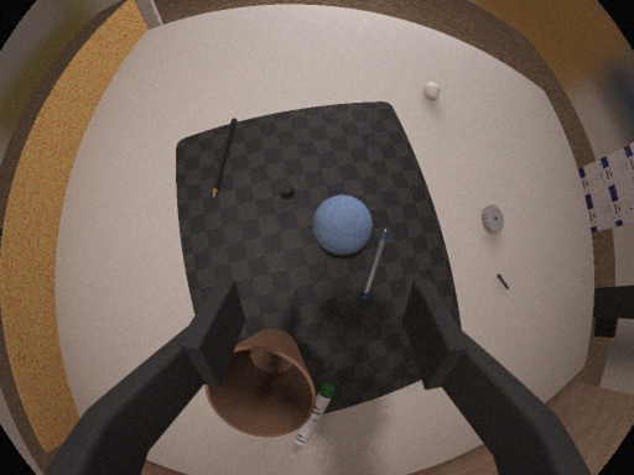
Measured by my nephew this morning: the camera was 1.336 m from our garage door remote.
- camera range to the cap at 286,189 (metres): 0.266
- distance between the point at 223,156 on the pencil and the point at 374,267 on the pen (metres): 0.248
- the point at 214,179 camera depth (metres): 0.278
